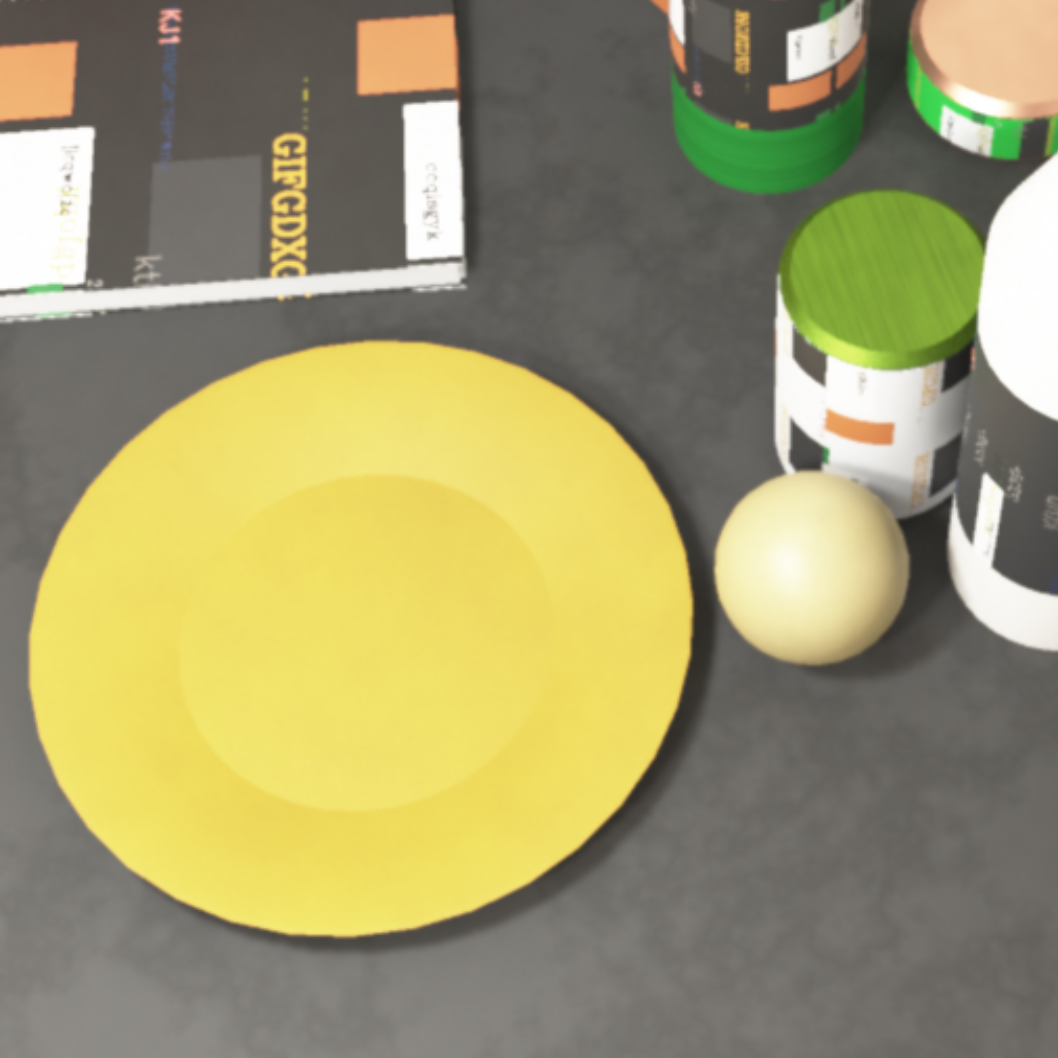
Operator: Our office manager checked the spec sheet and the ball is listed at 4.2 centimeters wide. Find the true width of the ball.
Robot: 4.2 centimeters, going by the figure you gave.
